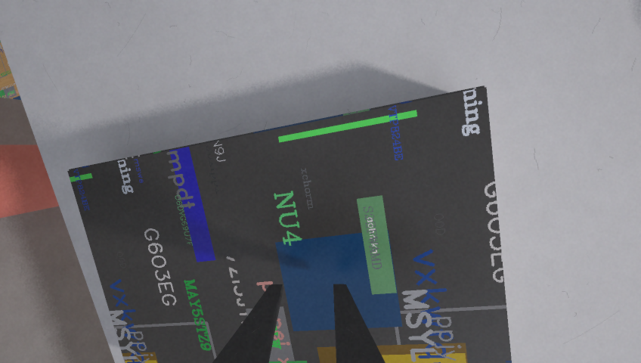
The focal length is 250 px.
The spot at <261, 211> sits 14.1 cm from the camera.
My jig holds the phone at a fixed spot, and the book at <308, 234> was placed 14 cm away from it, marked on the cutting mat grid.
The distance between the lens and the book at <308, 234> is 14 cm.
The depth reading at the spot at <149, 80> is 17.4 cm.
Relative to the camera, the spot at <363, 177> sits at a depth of 13 cm.
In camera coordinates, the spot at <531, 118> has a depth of 14 cm.
